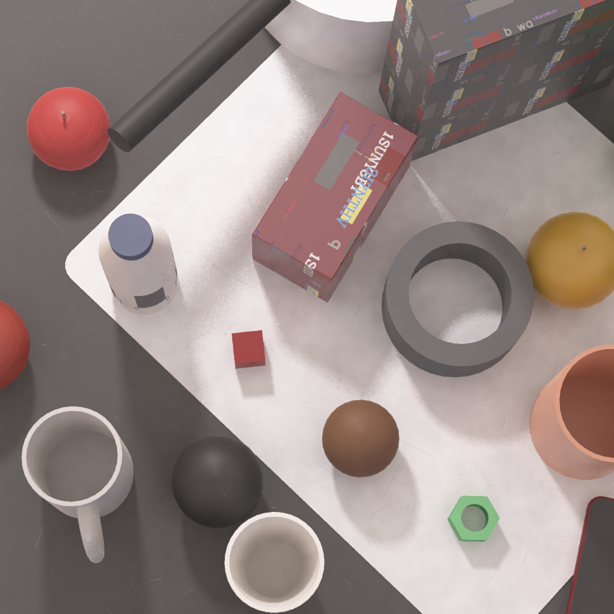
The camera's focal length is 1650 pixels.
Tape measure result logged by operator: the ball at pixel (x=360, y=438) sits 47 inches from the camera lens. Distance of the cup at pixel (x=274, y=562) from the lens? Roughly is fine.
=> 48 inches.
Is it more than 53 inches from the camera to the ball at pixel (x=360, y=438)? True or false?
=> False.
